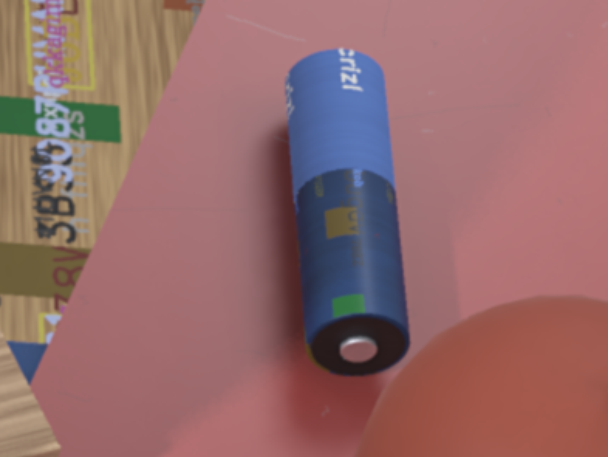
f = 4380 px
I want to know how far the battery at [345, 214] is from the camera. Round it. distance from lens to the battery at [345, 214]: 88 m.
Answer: About 88 centimetres, going by the photo. Is 88 m a typo?
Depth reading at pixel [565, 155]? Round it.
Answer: 93 centimetres
